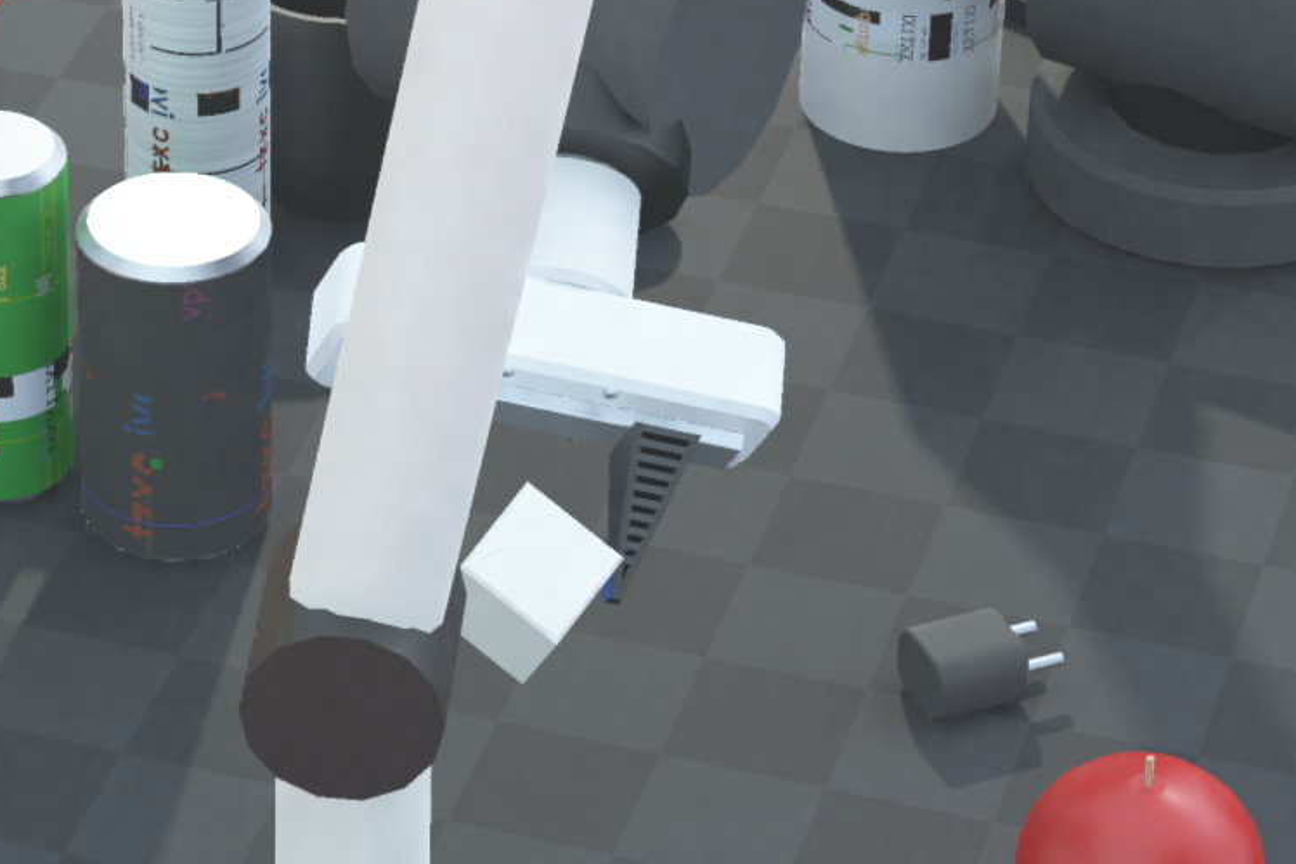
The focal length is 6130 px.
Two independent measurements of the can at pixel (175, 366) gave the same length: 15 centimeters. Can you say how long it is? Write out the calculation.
Physical size = 15.0 cm (as stated)
Answer: 15.0 cm
